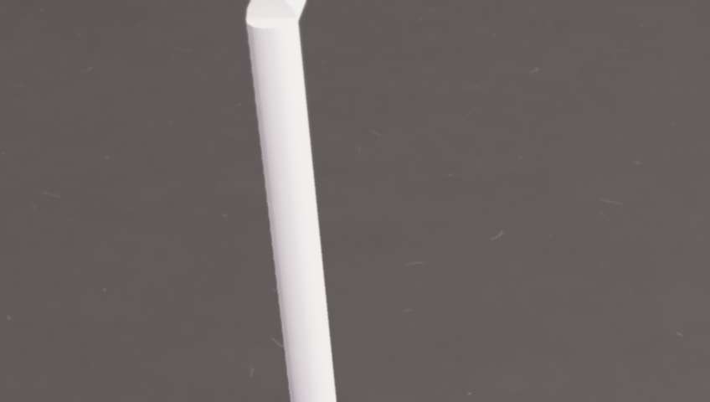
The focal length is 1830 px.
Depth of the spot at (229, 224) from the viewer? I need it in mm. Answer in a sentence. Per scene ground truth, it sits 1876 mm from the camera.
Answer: The camera is 1876 mm from the spot at (229, 224).
